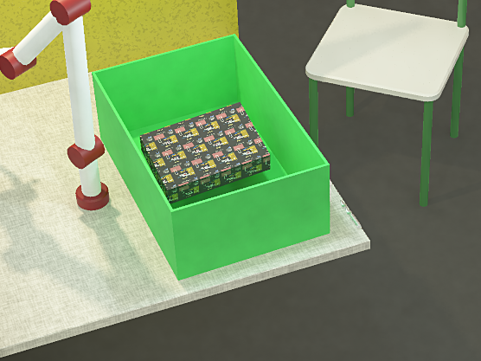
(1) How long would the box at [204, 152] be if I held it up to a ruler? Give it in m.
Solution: I'd say 0.29 metres.
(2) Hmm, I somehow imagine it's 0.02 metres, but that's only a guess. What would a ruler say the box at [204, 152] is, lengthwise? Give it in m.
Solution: It measures roughly 0.29 metres.
